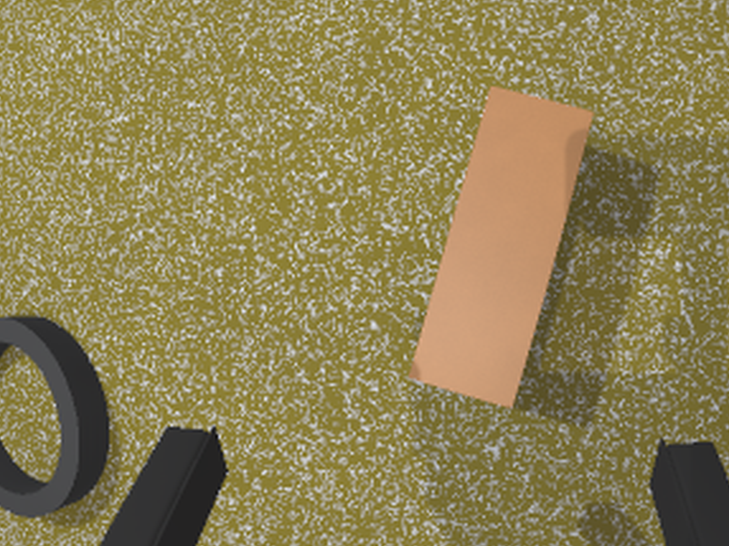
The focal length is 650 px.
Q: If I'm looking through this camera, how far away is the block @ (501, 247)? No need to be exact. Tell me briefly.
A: It's 20 centimeters away.
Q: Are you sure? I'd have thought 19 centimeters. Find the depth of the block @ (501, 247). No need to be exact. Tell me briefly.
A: It's about 20 centimeters away.
